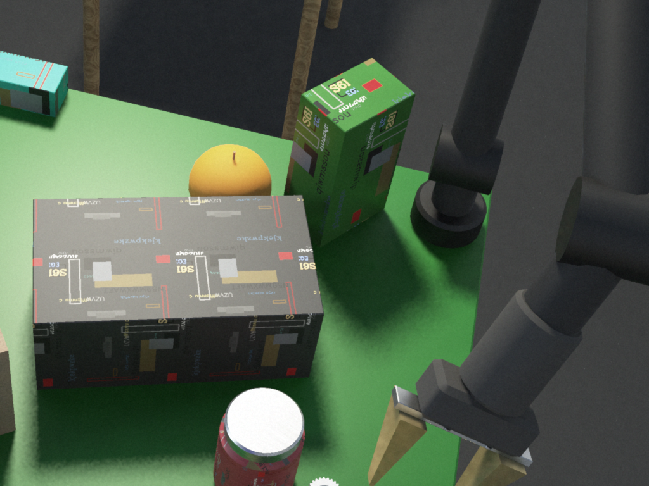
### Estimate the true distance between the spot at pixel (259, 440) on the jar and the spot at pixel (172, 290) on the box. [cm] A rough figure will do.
16 cm

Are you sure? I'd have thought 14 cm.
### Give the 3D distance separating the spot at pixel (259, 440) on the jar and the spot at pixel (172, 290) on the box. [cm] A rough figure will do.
16 cm

